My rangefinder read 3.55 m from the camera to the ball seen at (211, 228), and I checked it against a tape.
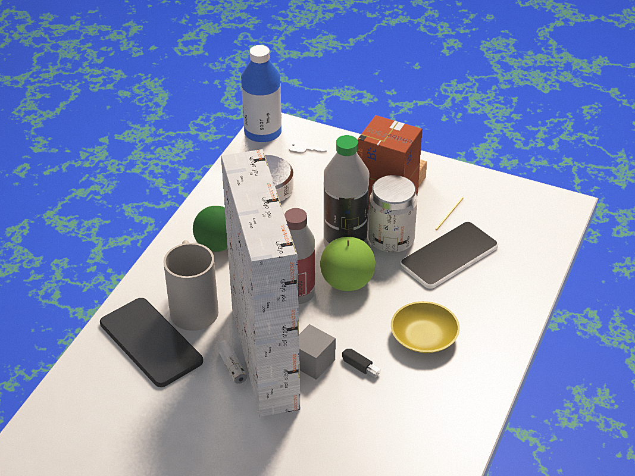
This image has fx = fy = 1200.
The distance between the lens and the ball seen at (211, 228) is 3.55 m.
